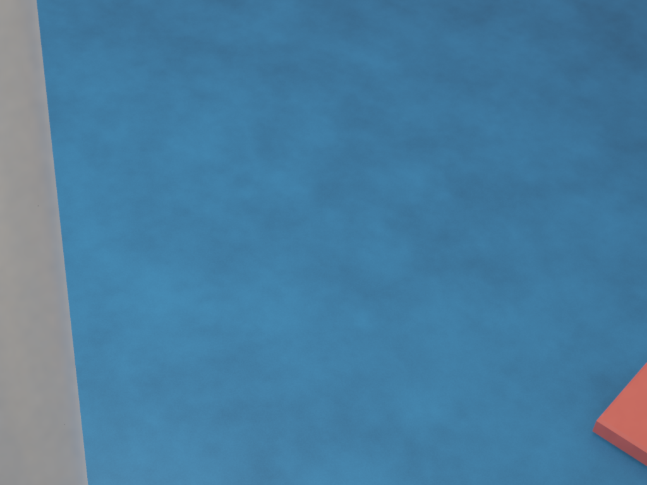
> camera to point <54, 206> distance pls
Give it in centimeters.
About 49.2 centimeters.
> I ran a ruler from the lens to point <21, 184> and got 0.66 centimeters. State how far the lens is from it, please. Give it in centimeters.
It looks closer to 46.2 centimeters, so I'd double-check that 0.66 centimeters.
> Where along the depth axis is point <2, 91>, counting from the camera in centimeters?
About 43.3 centimeters.
